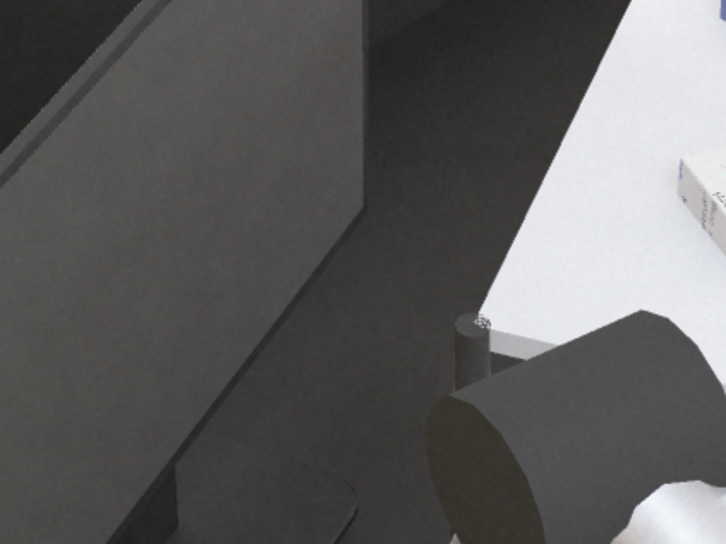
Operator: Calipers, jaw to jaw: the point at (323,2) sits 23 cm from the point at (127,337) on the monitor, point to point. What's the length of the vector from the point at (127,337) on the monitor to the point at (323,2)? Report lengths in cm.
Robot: 23 centimetres
